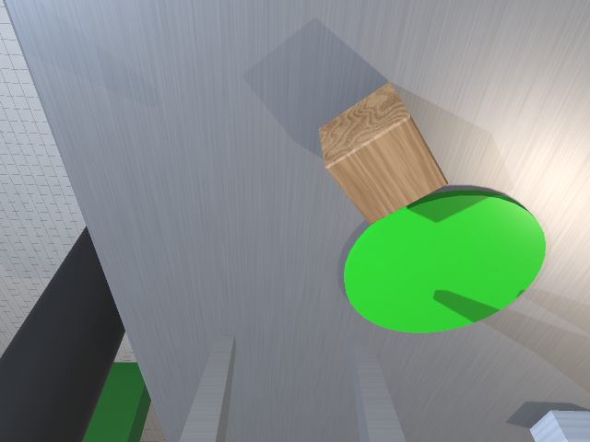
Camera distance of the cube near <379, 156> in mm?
Depth: 115 mm.
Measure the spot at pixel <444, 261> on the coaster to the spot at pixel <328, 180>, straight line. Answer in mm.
Estimated: 72 mm.
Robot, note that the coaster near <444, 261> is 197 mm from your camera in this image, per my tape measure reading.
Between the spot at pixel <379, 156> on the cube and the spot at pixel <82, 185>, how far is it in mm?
130 mm
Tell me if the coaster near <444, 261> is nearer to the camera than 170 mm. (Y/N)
N
